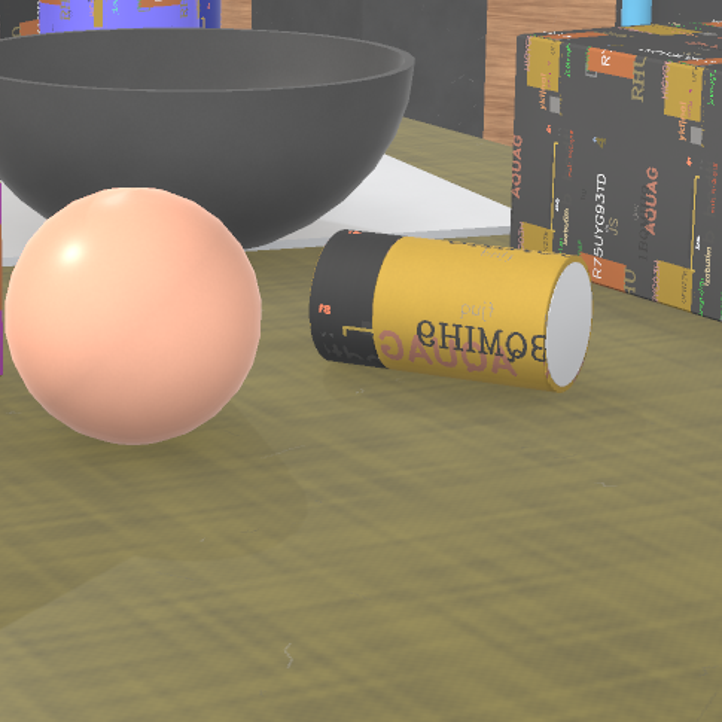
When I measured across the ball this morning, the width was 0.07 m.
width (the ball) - 0.07 m
